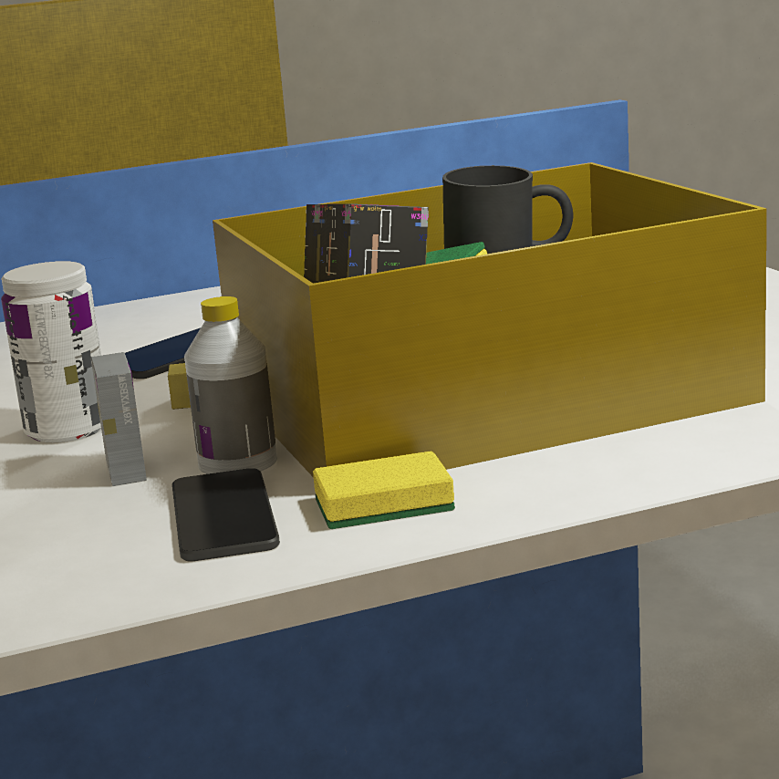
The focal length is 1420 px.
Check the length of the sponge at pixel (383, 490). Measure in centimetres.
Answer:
10.4cm
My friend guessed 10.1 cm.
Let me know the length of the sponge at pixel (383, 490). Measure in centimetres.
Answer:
10.4cm
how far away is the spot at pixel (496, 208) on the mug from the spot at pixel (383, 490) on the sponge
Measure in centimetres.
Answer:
32.1cm
